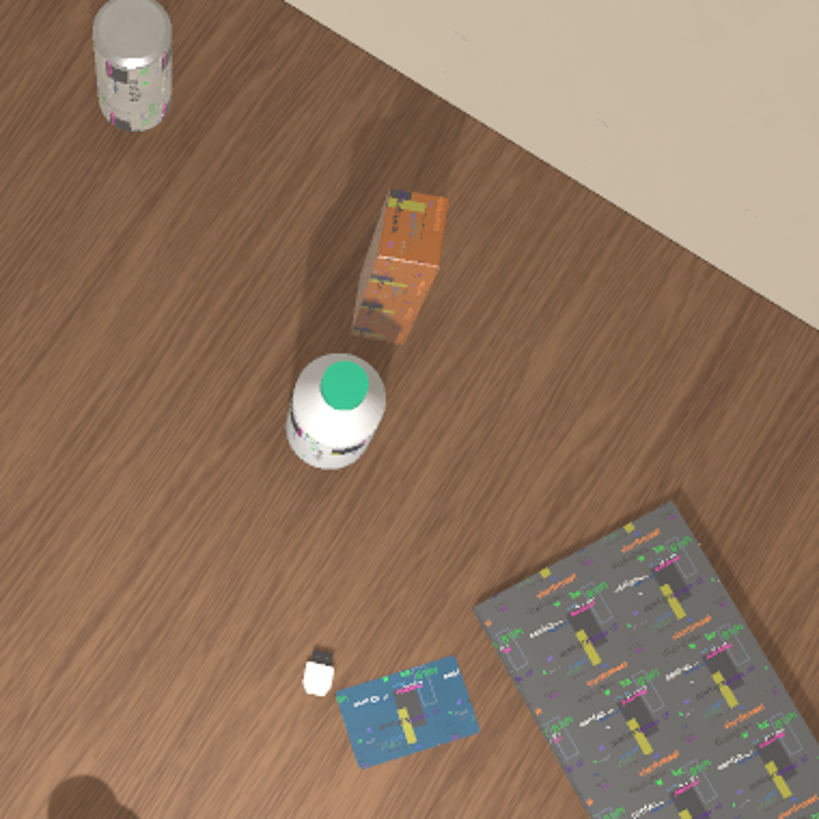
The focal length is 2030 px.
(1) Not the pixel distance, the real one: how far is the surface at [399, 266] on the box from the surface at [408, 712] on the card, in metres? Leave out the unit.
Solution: 0.32
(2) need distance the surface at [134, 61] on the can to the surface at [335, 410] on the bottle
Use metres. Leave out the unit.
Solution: 0.27
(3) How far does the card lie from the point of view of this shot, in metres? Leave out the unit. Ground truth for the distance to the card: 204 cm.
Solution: 2.04
